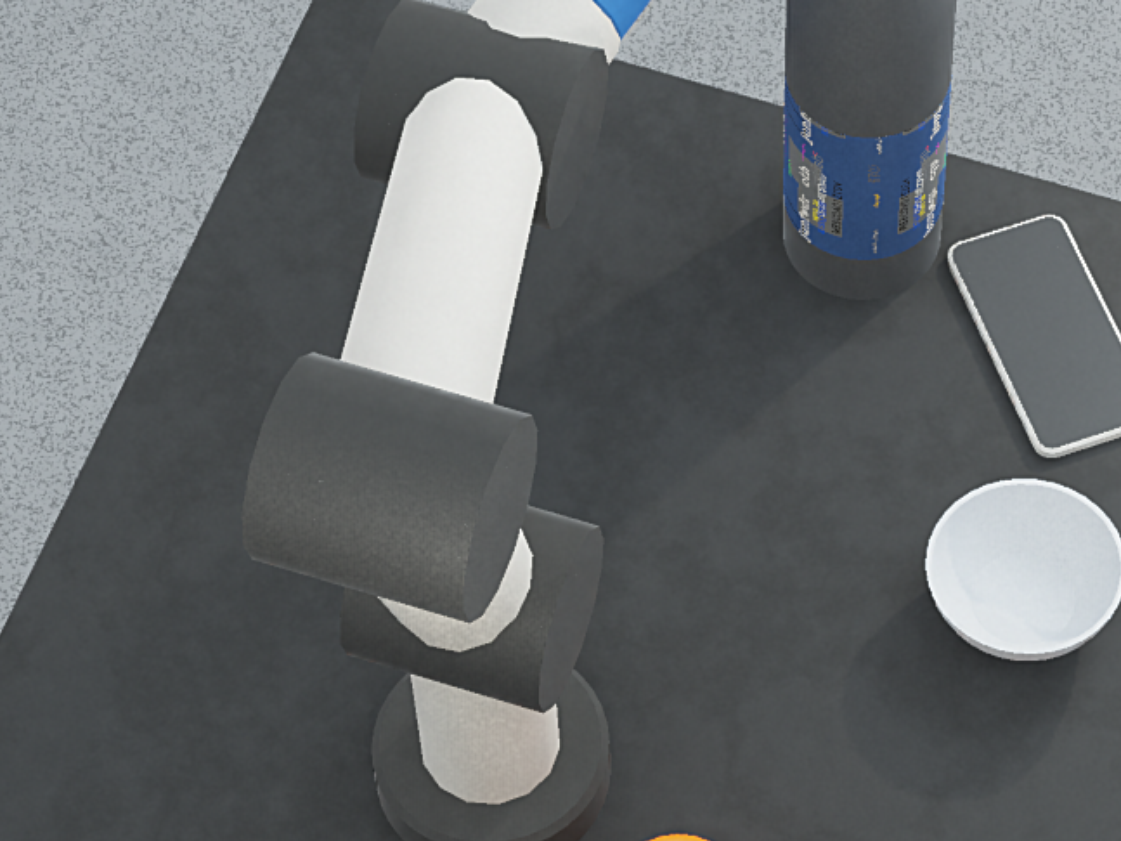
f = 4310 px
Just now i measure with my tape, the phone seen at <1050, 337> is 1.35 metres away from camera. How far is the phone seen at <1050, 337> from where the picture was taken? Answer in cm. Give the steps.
Distance from the camera = 135.0 cm (as stated)
So the depth is 135.0 cm.
